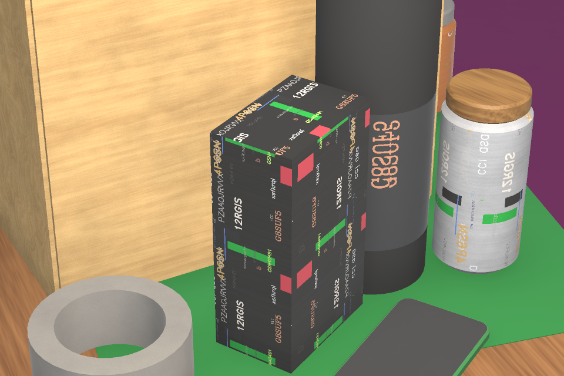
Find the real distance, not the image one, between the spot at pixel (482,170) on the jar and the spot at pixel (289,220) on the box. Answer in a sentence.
The distance from the spot at pixel (482,170) on the jar to the spot at pixel (289,220) on the box is 18.5 centimeters.
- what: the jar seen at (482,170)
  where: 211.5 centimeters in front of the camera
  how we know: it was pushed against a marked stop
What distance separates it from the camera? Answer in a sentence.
Seen from the camera, the jar seen at (482,170) lies at a depth of 211.5 centimeters.
